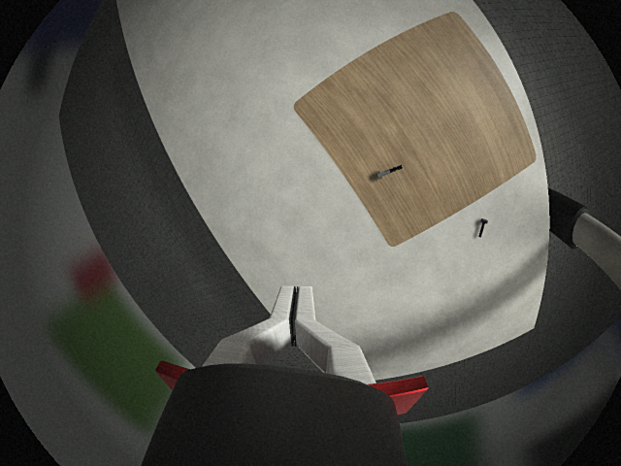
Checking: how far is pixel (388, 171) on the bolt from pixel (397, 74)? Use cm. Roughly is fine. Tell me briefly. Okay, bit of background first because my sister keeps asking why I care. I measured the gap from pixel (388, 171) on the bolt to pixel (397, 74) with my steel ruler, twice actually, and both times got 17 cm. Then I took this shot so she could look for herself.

17 cm, as you mentioned.

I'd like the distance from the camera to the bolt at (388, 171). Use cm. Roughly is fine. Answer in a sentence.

It's 32 cm away.

